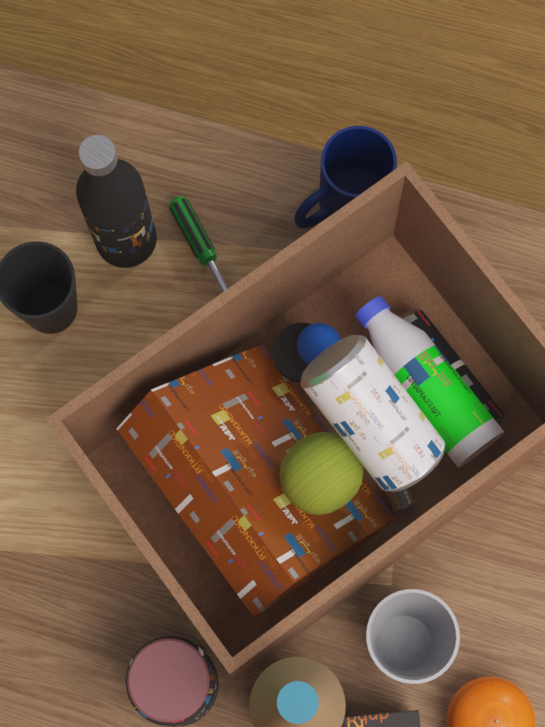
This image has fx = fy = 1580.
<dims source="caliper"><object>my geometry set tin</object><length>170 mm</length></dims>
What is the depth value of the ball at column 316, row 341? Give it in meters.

1.39

